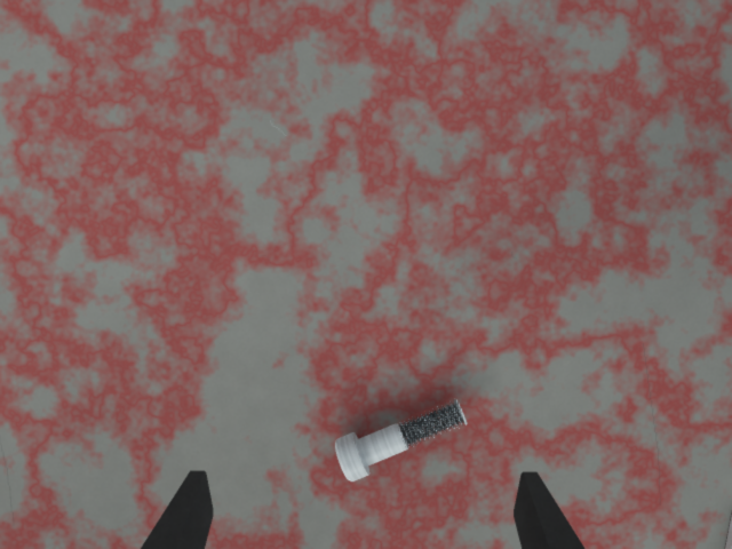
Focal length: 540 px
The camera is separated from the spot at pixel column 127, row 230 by 15.5 centimetres.
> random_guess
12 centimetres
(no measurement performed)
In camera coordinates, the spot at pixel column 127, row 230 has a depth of 15.5 centimetres.
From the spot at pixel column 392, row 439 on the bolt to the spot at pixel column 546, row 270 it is 6.5 centimetres.
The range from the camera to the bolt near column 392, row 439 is 15 centimetres.
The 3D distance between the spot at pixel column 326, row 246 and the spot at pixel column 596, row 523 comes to 11.6 centimetres.
